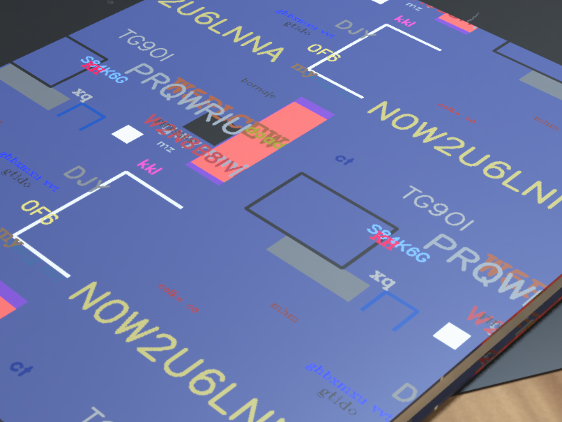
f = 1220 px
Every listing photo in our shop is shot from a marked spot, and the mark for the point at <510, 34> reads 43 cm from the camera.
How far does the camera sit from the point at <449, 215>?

~33.2 cm

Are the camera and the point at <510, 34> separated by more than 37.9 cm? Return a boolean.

true

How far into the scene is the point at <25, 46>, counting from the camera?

~41 cm

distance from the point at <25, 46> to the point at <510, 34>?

~16.7 cm

